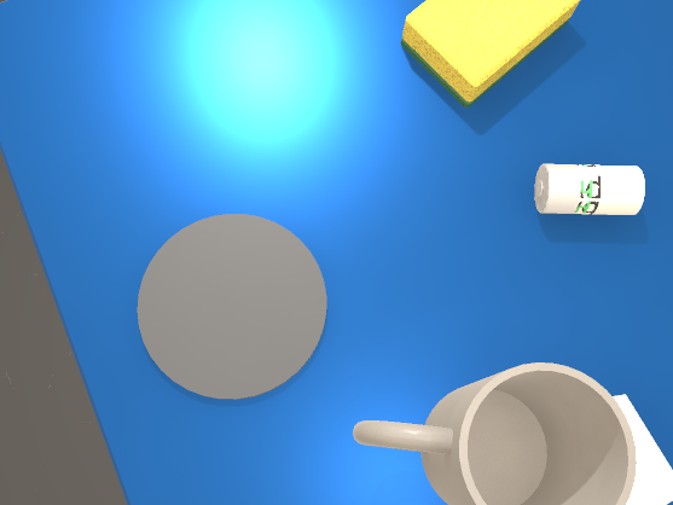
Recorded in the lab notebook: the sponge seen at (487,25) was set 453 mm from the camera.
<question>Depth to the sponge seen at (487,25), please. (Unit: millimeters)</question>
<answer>According to the information above, 453 mm.</answer>
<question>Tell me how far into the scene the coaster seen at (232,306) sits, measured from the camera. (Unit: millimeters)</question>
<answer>The depth is 431 mm.</answer>
